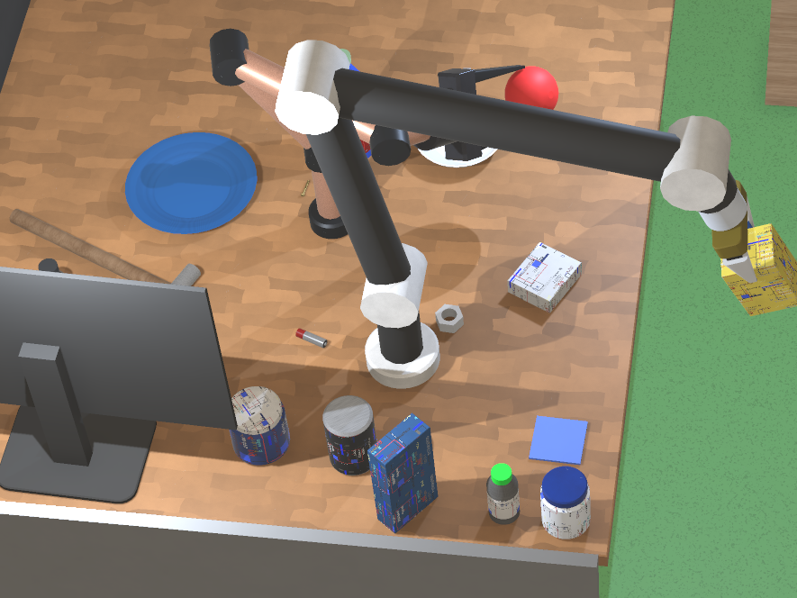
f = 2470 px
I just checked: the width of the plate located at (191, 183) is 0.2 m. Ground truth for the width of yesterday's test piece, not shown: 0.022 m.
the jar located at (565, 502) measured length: 0.1 m
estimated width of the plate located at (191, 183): 0.2 m
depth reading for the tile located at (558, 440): 3.4 m
